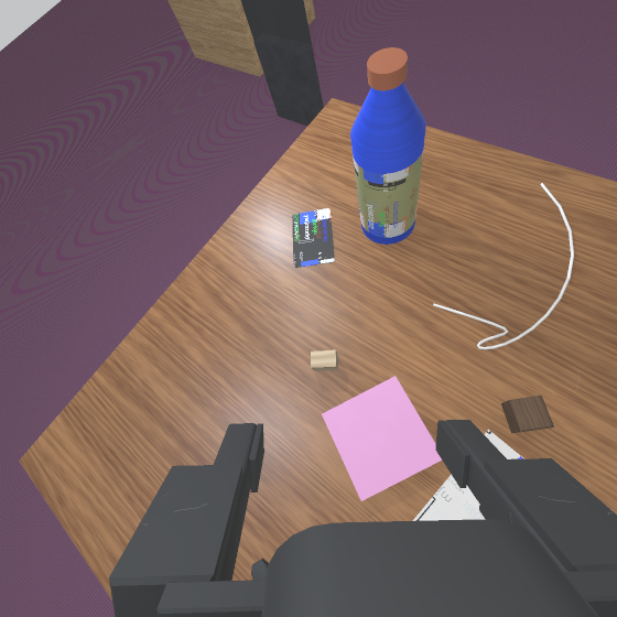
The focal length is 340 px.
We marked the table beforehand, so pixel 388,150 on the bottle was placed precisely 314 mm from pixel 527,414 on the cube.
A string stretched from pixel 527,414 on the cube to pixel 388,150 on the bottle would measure 314 mm.
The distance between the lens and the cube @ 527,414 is 355 mm.
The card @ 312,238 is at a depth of 541 mm.
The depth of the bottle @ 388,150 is 354 mm.
